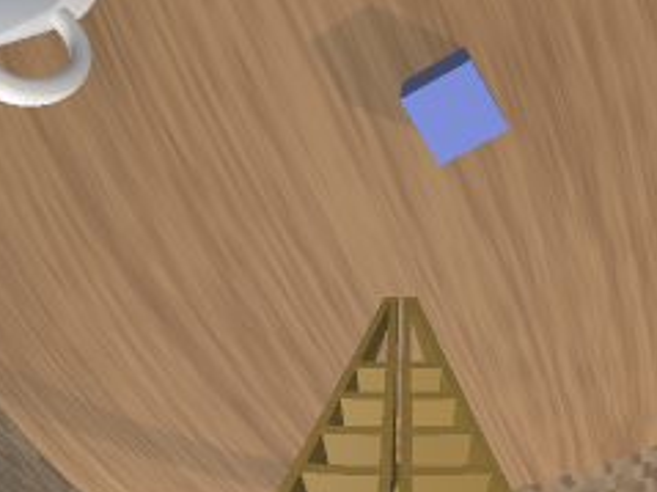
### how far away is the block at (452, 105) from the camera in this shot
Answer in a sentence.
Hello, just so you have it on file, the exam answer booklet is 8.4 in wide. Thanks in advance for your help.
The depth is 7 in.

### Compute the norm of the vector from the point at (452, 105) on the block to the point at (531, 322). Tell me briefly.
Roughly 5.4 in in a straight line.

